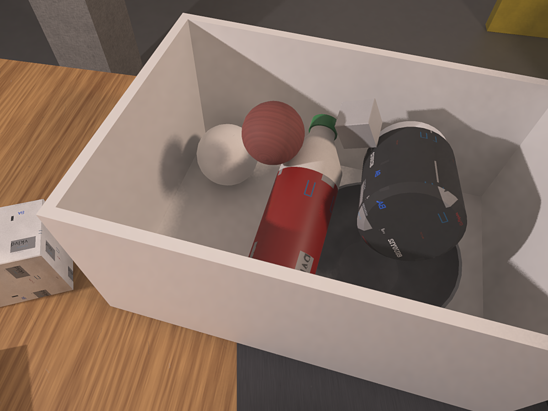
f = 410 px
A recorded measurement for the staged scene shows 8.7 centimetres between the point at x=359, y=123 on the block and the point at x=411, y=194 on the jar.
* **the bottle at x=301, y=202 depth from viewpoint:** 35.8 centimetres.
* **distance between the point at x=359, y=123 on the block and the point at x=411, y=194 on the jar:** 8.7 centimetres.
